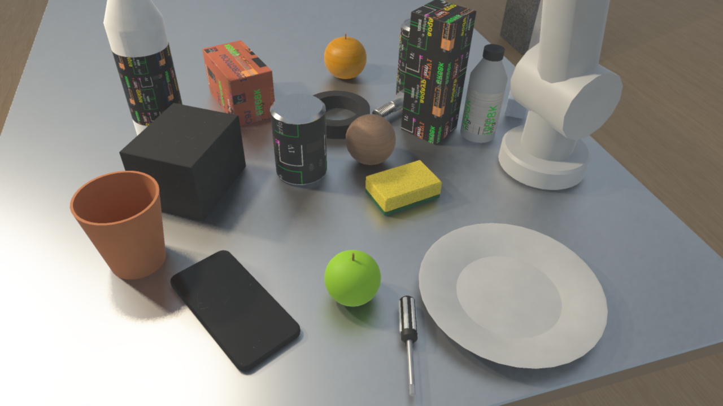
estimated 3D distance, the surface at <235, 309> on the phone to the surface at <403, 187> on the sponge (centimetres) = 27
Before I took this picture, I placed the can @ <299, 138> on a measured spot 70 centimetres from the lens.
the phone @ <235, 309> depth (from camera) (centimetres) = 58
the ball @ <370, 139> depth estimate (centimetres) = 75
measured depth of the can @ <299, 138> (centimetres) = 70
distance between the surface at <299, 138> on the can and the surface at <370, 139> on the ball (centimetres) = 10
